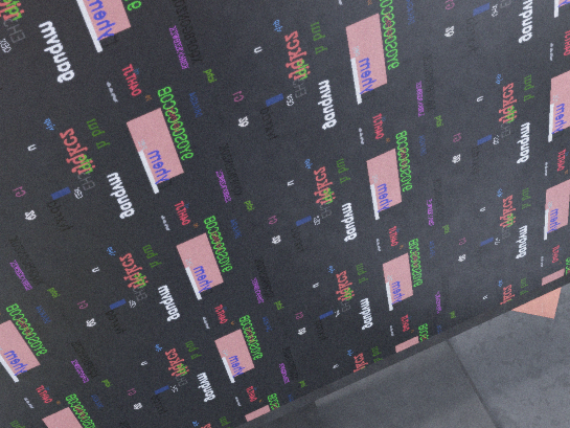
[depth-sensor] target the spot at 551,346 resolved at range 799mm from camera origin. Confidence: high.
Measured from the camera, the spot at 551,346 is 799mm away.
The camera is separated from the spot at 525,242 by 648mm.
